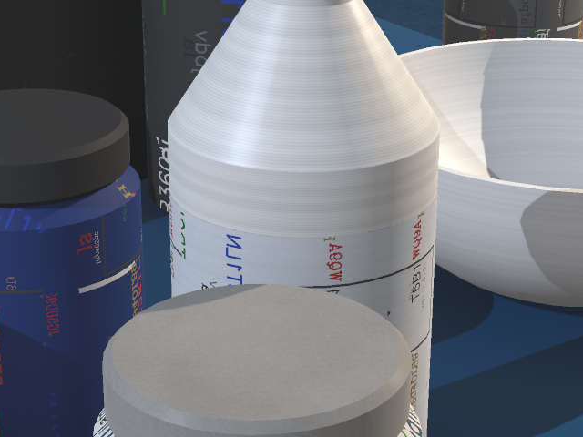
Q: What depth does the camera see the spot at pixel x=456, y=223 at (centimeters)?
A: It's 51.1 cm away.
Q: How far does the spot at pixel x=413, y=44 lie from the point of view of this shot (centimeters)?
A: Approximately 86 cm.
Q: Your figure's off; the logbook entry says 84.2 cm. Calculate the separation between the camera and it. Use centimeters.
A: Depth: 84.2 cm.
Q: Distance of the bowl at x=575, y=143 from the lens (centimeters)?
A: Depth: 63 cm.
